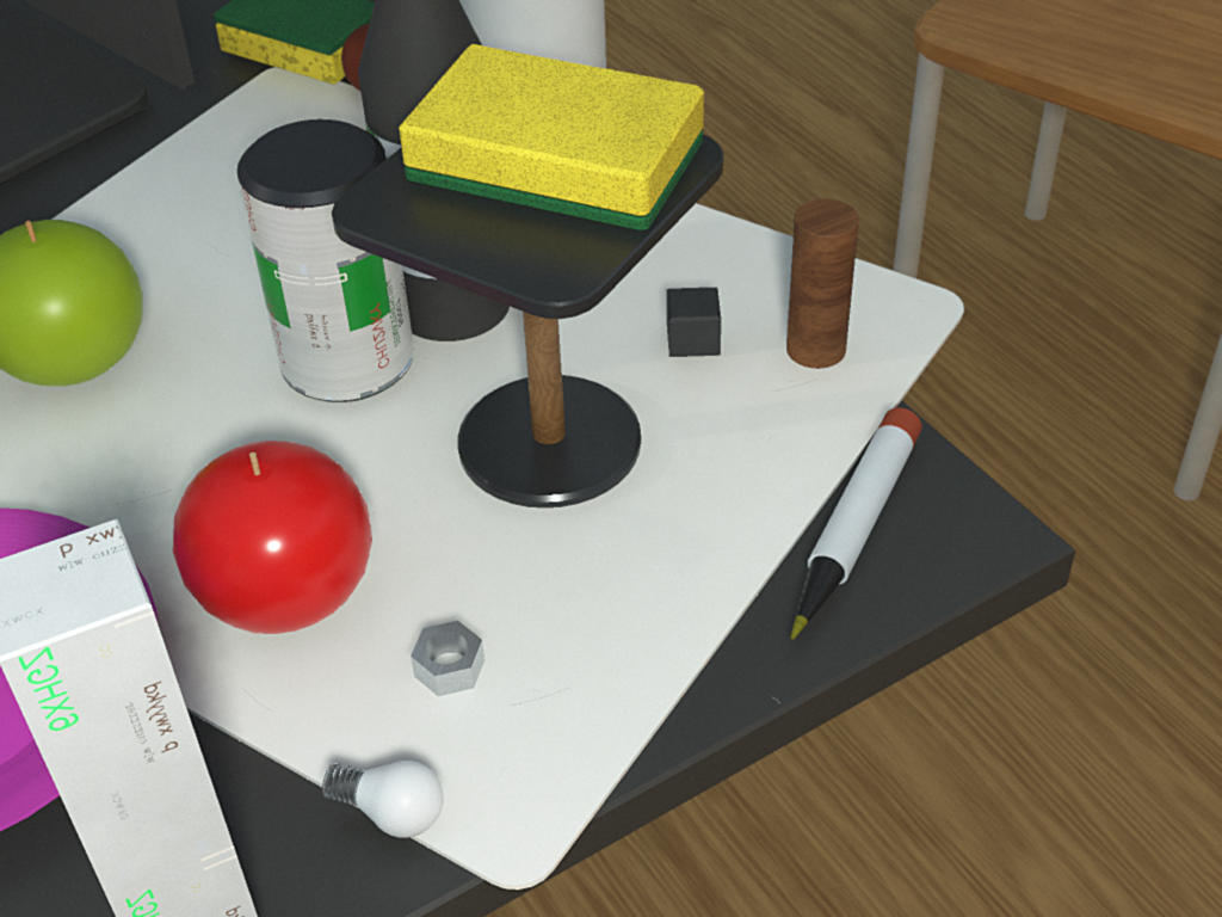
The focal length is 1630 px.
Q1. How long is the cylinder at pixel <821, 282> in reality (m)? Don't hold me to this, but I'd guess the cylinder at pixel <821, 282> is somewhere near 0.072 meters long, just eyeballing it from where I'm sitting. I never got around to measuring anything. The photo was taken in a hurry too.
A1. 0.085

